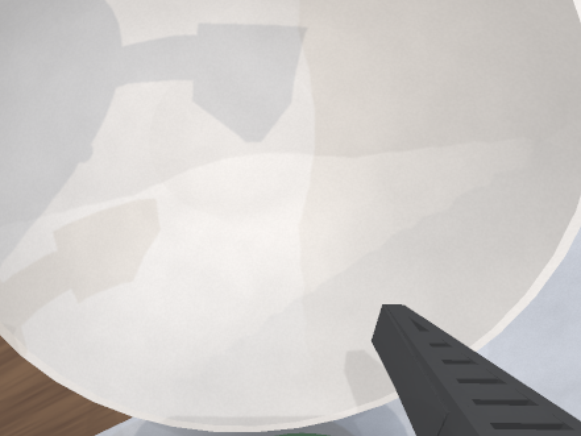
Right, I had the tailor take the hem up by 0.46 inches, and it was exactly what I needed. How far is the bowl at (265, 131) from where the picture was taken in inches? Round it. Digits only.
6
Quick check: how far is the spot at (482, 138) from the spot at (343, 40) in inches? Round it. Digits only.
2
